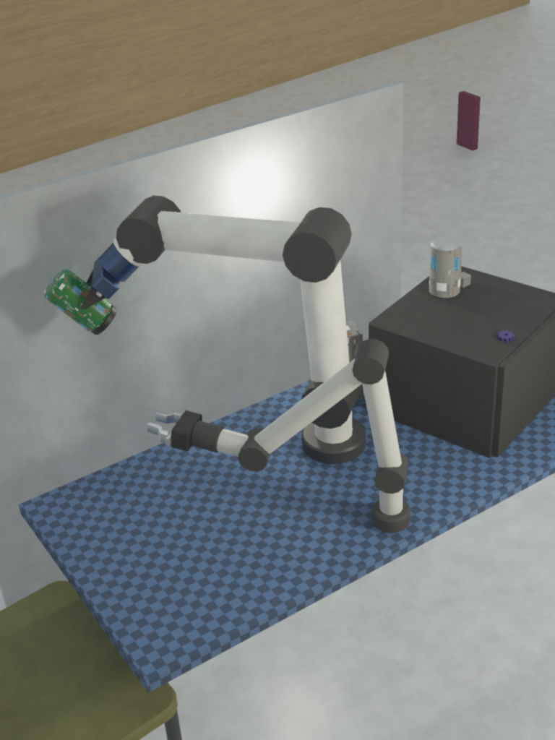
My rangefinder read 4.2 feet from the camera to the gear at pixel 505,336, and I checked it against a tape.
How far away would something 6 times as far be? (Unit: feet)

25.2

